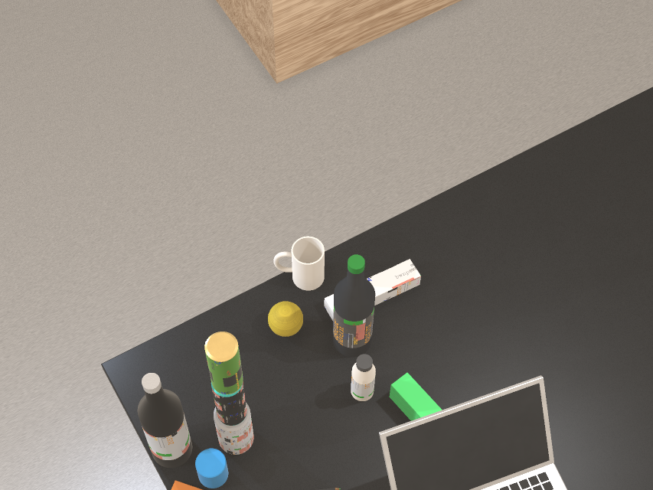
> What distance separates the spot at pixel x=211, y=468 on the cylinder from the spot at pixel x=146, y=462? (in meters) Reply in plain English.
Roughly 0.95 m in a straight line.
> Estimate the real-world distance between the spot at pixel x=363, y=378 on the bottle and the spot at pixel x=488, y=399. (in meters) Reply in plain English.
I get 0.24 m.
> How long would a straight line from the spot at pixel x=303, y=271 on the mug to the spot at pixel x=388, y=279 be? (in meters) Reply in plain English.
About 0.17 m apart.
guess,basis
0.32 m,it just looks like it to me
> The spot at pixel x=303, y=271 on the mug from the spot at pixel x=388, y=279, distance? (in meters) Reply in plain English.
They're about 0.17 m apart.
